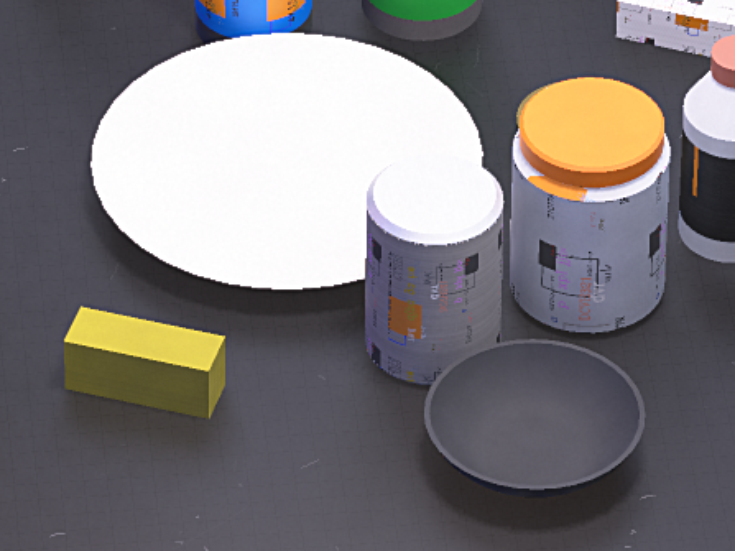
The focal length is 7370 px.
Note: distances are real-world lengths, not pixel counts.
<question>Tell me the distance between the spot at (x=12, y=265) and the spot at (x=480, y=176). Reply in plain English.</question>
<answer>Straight-line distance, the spot at (x=12, y=265) to the spot at (x=480, y=176): 0.28 m.</answer>
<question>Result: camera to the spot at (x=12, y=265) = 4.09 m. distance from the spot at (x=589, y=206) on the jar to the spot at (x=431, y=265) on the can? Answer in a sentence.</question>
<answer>The direct distance between the spot at (x=589, y=206) on the jar and the spot at (x=431, y=265) on the can works out to 0.09 m.</answer>
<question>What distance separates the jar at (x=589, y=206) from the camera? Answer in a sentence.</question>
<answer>The camera is separated from the jar at (x=589, y=206) by 3.98 m.</answer>
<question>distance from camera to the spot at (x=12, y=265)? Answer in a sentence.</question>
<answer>In camera coordinates, the spot at (x=12, y=265) has a depth of 4.09 m.</answer>
